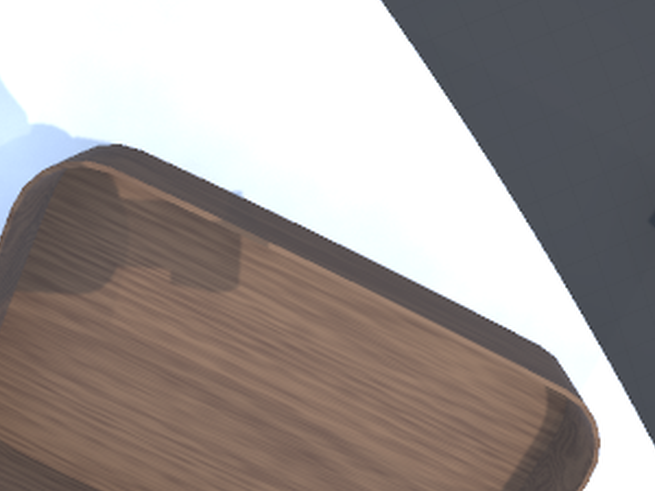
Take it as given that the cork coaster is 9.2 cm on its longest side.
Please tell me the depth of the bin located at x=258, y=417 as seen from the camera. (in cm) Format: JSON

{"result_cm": 38.8}

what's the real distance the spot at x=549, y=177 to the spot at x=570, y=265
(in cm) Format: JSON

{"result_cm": 3.8}

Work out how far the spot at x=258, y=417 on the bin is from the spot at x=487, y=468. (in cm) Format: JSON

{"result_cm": 10.5}

